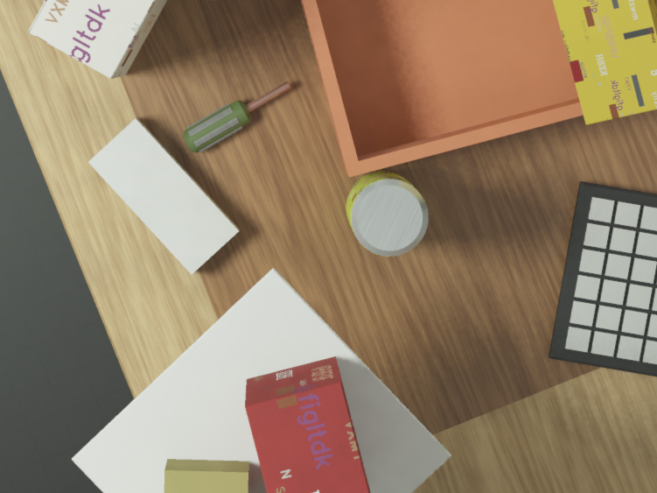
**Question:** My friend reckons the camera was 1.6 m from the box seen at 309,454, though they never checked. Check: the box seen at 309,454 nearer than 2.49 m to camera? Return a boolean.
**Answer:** True

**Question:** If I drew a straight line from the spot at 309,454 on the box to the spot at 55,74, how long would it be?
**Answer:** 0.45 m.

